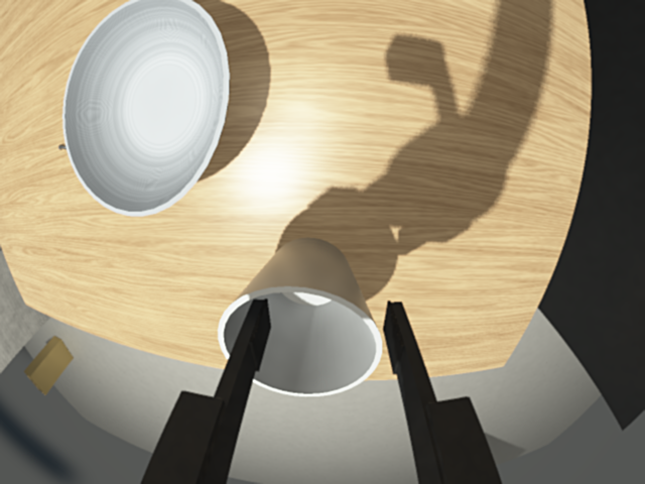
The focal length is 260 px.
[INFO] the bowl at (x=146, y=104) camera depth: 14.2 centimetres
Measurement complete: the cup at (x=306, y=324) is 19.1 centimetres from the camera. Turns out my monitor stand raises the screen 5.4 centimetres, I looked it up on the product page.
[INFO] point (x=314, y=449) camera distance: 183.2 centimetres
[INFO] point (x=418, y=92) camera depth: 14 centimetres
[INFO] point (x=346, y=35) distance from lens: 12.7 centimetres
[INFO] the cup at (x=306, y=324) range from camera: 19.1 centimetres
